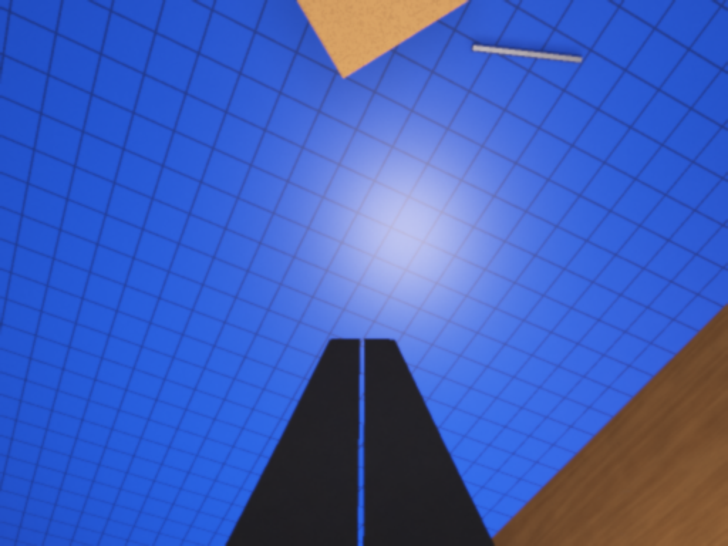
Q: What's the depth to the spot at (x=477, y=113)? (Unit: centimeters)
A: 33.3 cm
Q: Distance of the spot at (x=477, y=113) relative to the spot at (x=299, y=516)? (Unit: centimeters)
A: 29 cm
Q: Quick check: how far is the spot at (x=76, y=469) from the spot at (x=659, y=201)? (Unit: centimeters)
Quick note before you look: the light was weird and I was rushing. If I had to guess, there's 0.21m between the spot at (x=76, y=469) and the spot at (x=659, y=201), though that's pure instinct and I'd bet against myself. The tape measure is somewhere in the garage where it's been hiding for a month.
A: 52.1 cm
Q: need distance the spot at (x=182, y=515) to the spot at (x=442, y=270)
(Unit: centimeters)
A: 35.7 cm
